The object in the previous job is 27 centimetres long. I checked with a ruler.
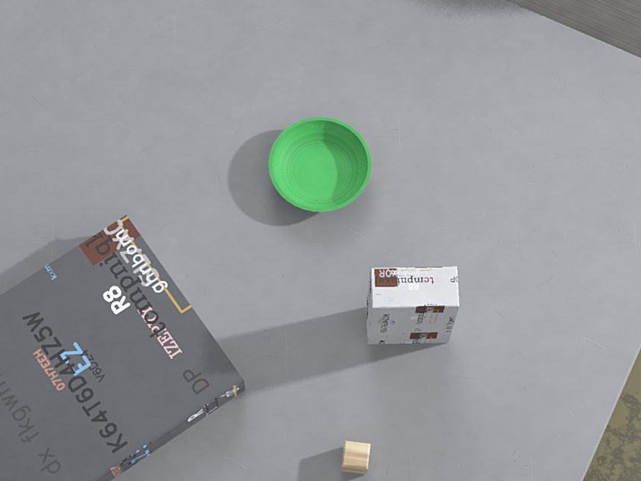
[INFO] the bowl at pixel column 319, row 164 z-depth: 136 centimetres
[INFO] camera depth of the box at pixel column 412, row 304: 122 centimetres
